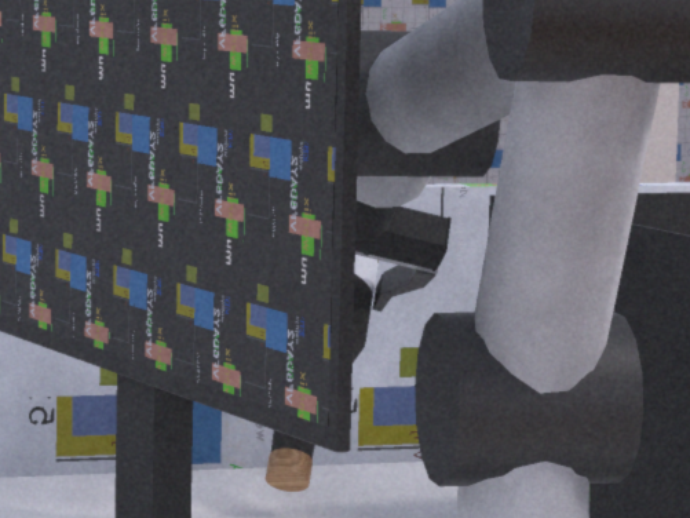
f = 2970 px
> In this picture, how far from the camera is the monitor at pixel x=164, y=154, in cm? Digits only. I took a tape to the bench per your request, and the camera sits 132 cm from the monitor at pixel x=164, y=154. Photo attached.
132
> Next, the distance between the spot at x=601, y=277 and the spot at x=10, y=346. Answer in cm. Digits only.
56
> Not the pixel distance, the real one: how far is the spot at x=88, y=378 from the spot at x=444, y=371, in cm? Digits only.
50
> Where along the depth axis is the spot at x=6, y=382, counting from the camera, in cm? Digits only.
167
